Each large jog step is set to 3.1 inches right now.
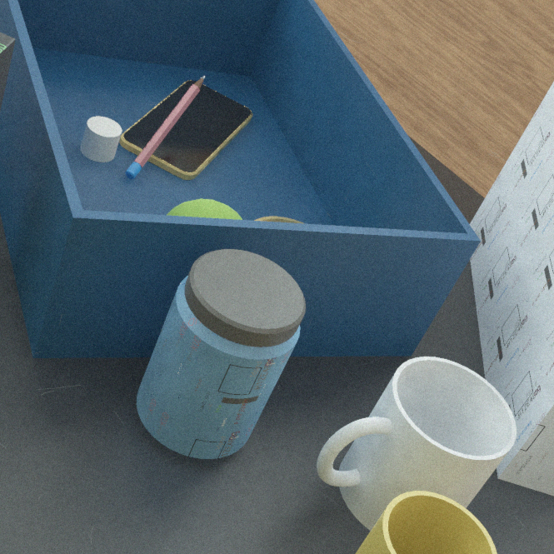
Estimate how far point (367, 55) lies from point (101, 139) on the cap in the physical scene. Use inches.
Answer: 26.9 inches
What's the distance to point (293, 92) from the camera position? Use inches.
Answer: 38.5 inches
